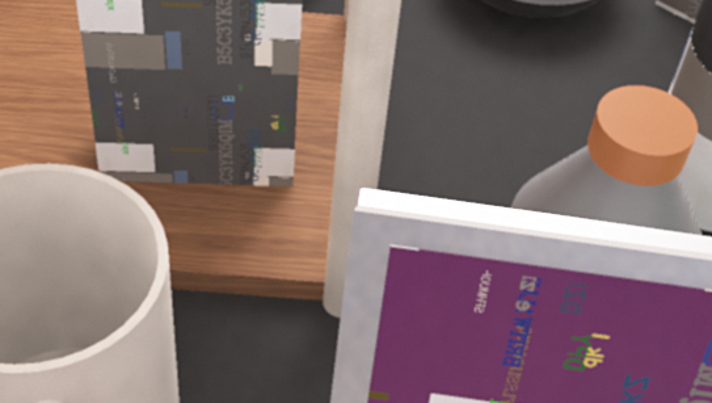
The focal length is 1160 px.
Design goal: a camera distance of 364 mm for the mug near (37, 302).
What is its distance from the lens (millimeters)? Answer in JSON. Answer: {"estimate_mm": 447}
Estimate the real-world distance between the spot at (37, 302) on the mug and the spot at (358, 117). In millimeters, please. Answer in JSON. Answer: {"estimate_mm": 146}
